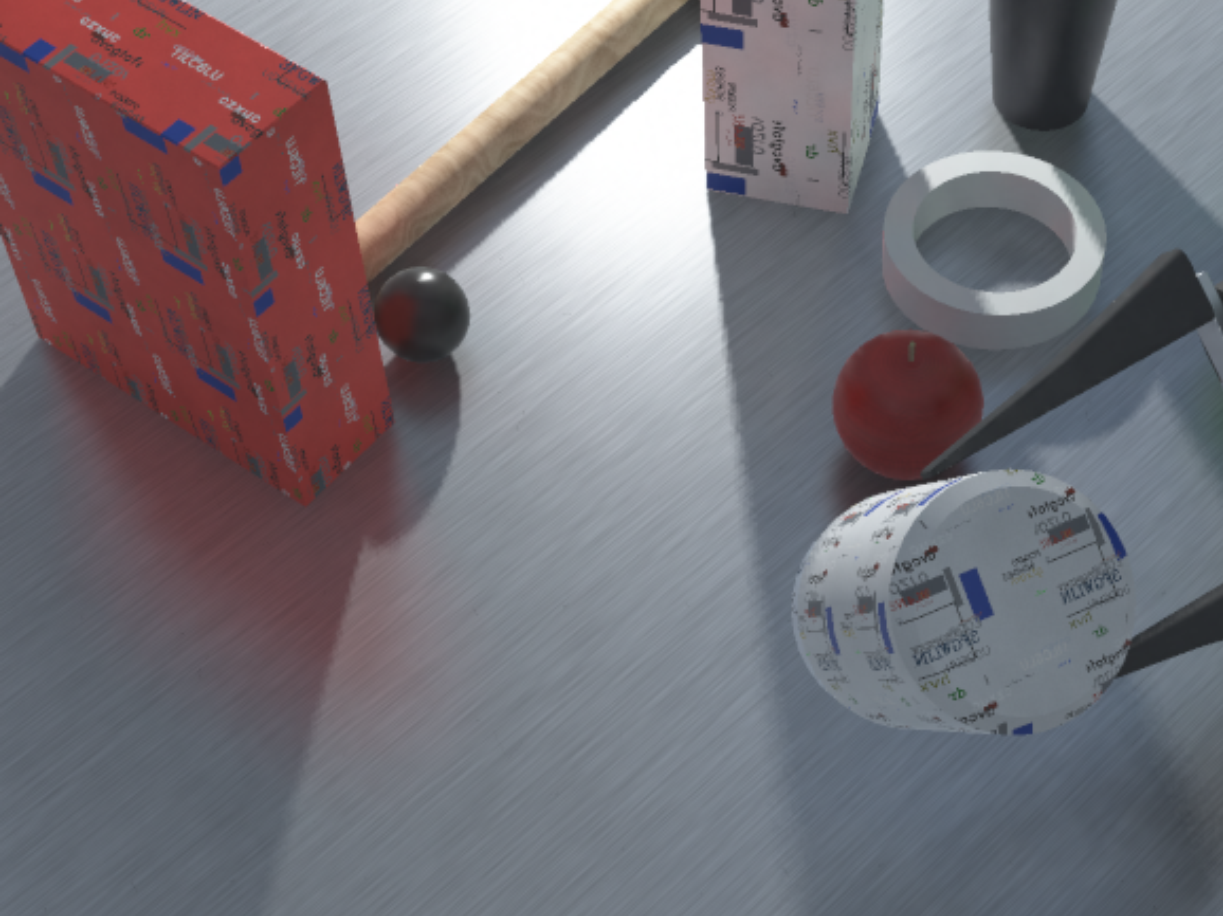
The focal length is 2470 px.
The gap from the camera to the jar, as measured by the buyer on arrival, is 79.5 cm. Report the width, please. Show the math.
Depth ≈ 79.5 cm (as stated)
Opposite edges: (963, 477), (963, 730)
Apparent size = 730 − 477 = 253 px
Physical size = depth × apparent size / focal length = 79.5 × 253 / 2470 = 8.1 cm
